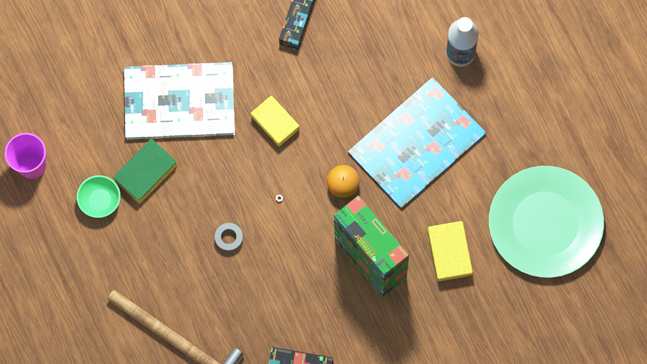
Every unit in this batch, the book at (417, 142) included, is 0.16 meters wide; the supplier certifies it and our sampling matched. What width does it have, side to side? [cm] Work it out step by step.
Physical span = 16.0 cm (as stated)
Answer: 16.0 cm
